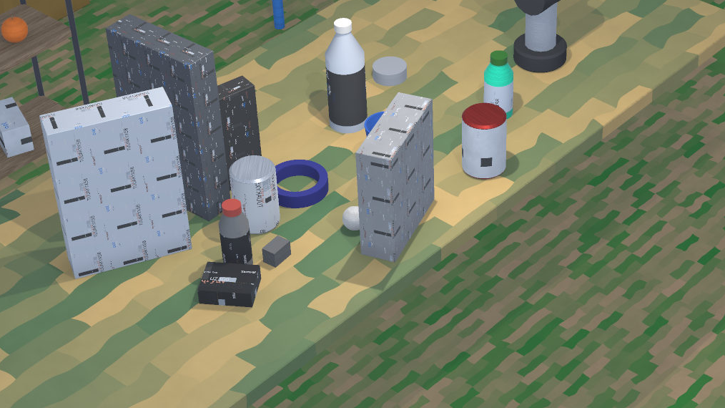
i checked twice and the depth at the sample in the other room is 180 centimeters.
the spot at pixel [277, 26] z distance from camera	434 centimeters.
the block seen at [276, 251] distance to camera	255 centimeters.
